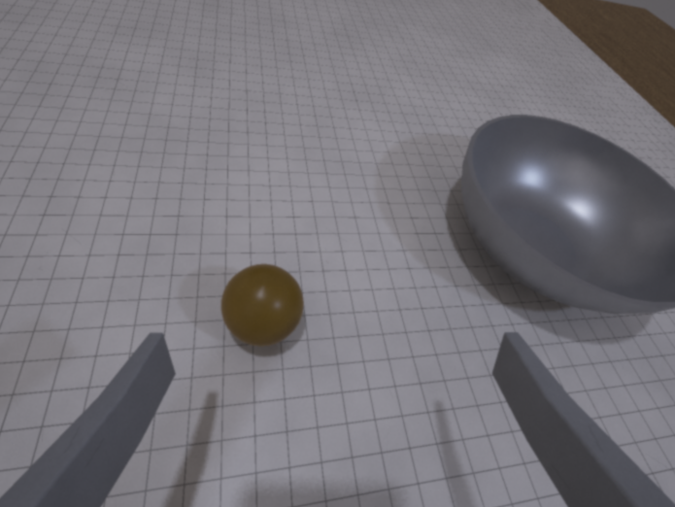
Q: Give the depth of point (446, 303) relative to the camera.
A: 21.8 cm
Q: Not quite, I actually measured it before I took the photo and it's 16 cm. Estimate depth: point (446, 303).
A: 16 cm
